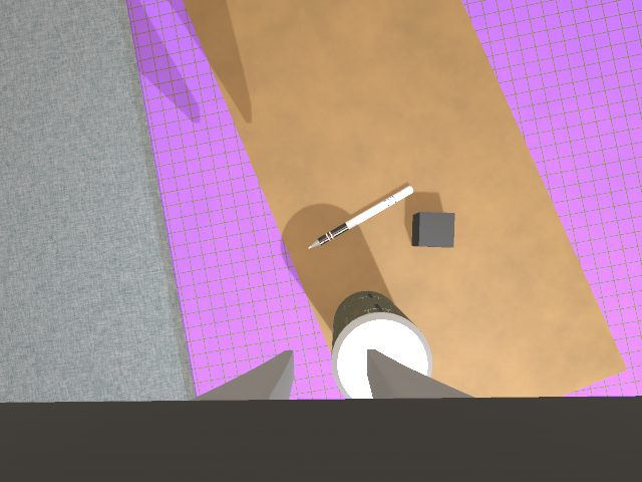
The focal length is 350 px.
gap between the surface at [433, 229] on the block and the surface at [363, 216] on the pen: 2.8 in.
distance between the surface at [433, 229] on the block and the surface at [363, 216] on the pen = 2.8 in
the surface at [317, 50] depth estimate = 15 in
